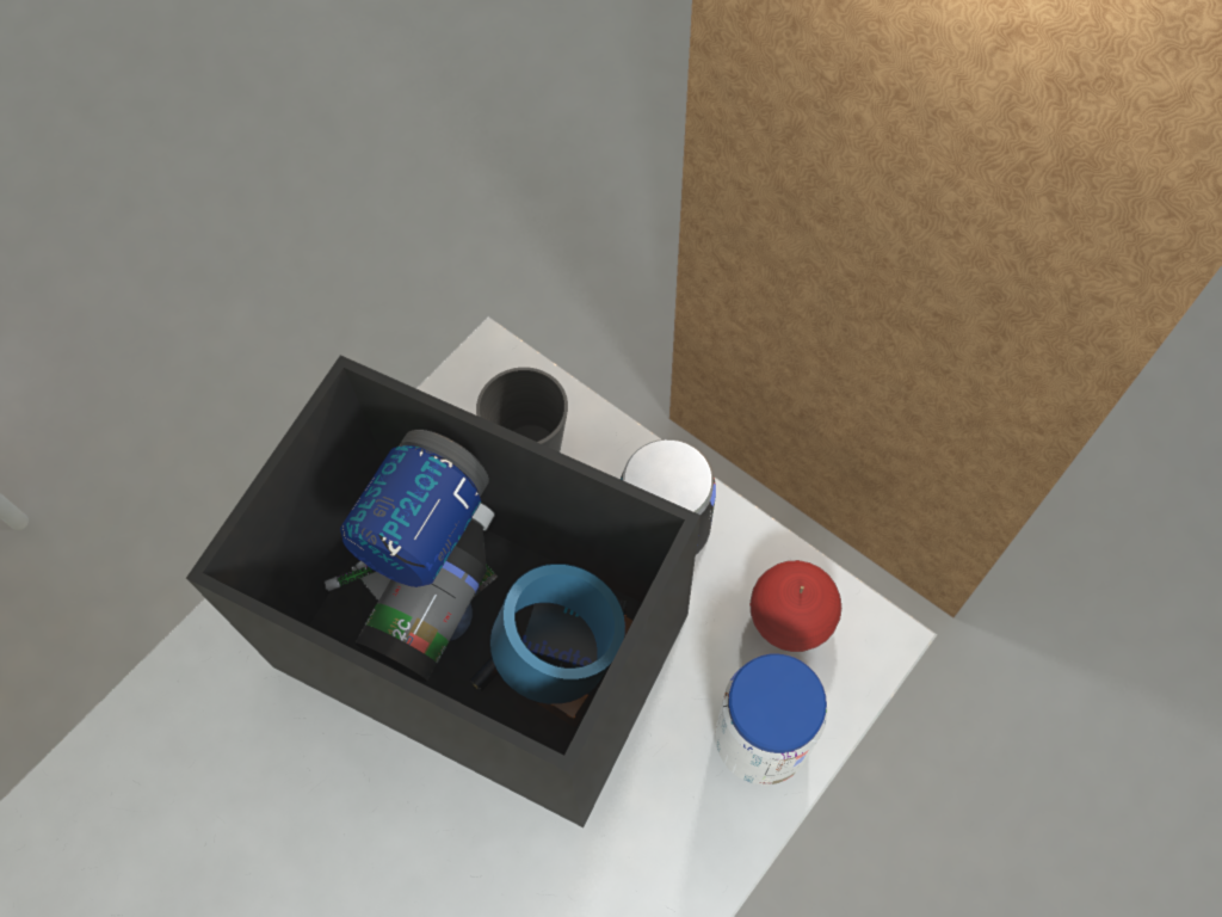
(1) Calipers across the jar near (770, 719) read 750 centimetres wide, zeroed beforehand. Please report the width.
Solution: About 7.3 centimetres, going by the photo. Is 750 centimetres a typo?
